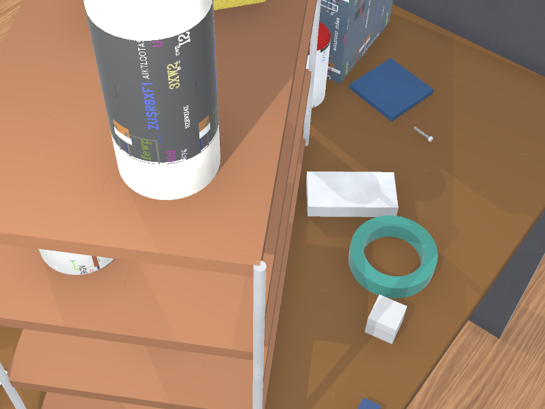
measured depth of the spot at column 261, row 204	578 mm
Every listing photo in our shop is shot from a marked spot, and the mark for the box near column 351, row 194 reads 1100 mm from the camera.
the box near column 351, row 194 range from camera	1100 mm
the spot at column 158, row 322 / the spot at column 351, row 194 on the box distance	477 mm
